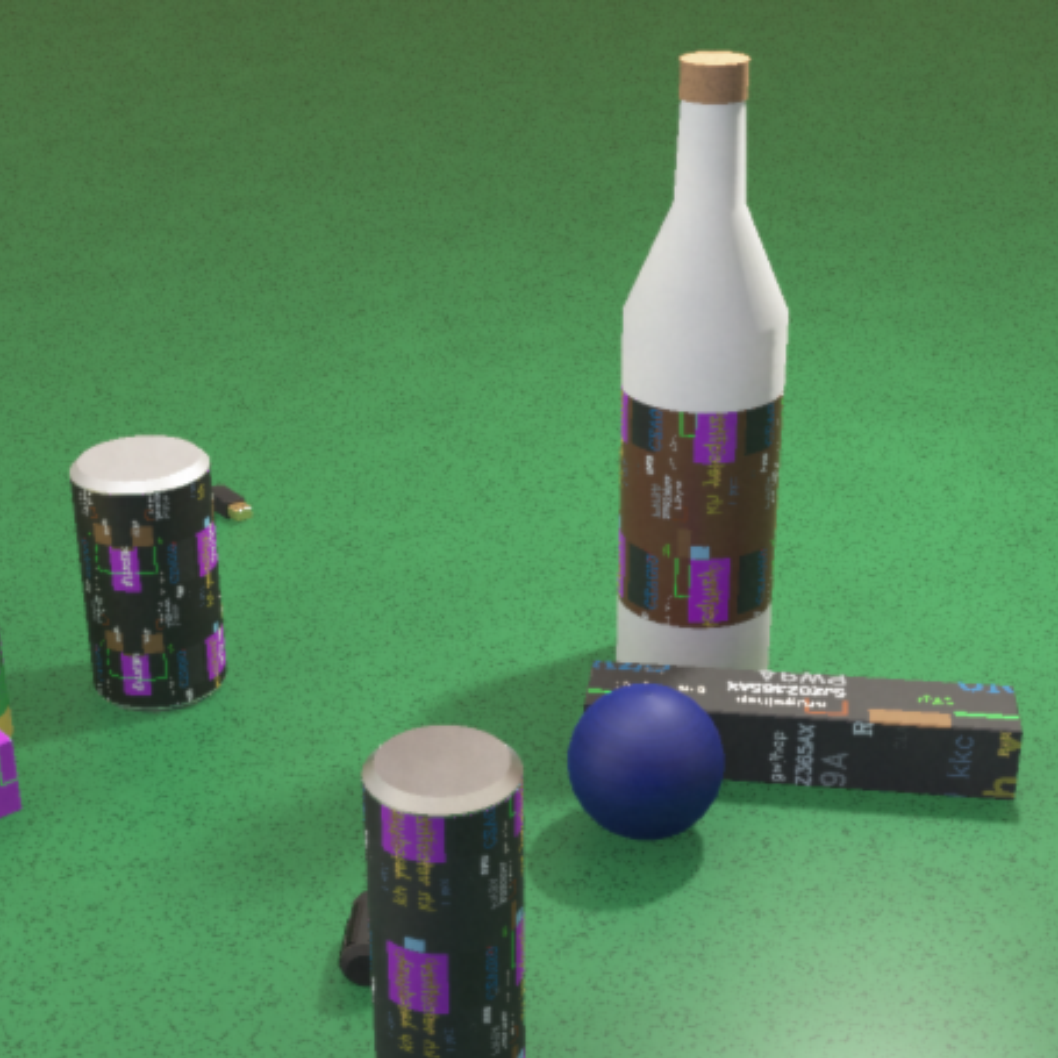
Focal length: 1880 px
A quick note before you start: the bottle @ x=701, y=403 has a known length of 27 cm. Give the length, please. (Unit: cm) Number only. 27
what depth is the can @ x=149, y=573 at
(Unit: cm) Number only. 82.9
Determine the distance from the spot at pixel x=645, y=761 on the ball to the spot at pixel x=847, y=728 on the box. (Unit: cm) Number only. 10.6
